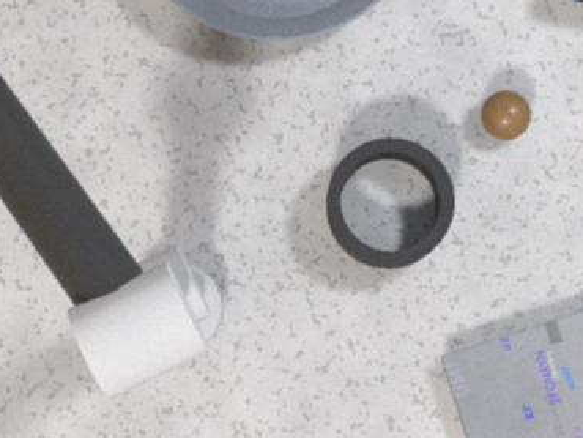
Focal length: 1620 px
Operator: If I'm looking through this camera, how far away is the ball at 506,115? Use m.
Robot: 1.25 m.
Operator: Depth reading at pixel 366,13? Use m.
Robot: 1.3 m.
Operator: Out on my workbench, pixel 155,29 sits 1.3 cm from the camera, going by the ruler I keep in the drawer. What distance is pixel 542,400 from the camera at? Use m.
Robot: 1.25 m.
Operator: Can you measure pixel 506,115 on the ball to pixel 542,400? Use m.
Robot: 0.22 m.
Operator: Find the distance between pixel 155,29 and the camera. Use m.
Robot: It looks closer to 1.3 m, so I'd double-check that 1.3 cm.
